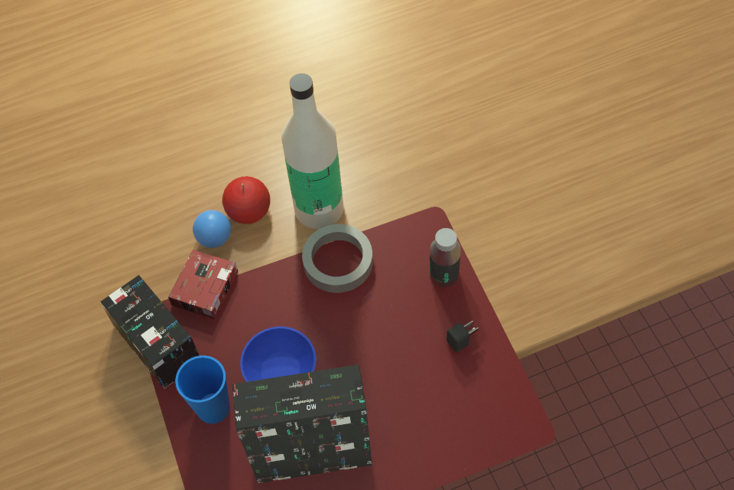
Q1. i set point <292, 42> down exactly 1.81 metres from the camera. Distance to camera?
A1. 1.81 metres.

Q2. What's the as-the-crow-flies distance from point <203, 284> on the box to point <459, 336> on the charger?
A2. 0.38 metres.

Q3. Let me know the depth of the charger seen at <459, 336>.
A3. 1.47 metres.

